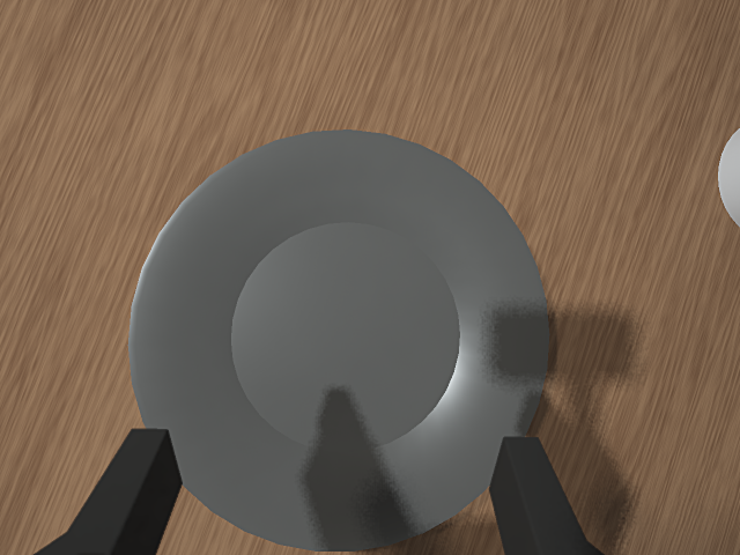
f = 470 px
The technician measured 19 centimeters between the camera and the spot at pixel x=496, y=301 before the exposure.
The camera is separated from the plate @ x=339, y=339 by 18.7 centimeters.
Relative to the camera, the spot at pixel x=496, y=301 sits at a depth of 19 centimeters.
